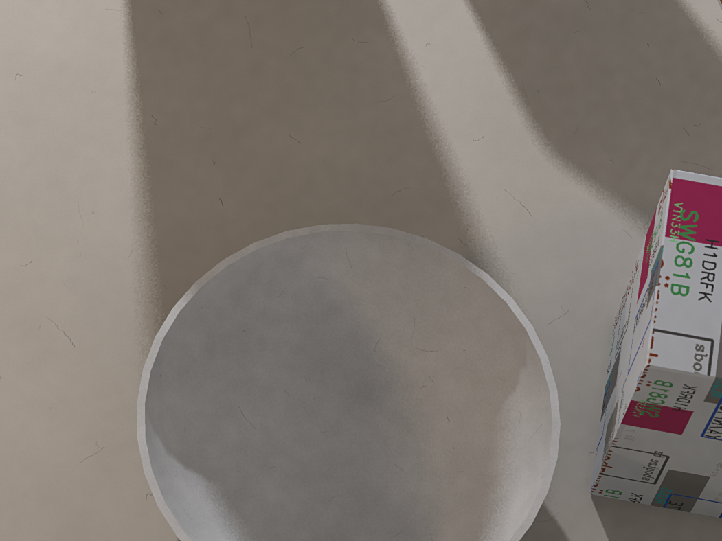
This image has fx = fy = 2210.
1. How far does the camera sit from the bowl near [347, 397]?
35 in
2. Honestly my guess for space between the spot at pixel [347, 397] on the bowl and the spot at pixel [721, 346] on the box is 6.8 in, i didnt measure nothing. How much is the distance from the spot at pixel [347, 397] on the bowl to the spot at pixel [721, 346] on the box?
7.2 in
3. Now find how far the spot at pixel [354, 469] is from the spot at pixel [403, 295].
2.8 in
